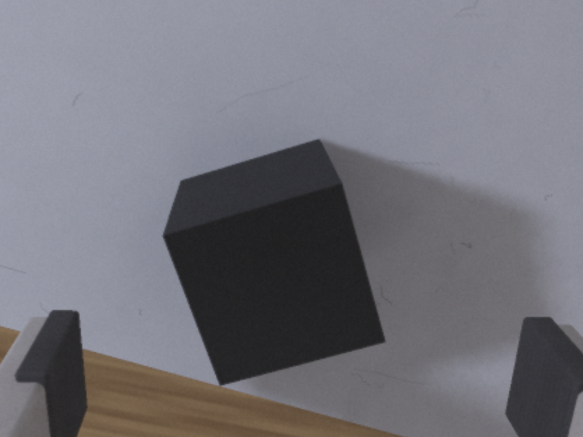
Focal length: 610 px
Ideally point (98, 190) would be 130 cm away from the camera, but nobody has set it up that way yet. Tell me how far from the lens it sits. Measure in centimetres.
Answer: About 11.9 cm
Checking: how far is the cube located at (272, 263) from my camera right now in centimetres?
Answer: About 9.6 cm
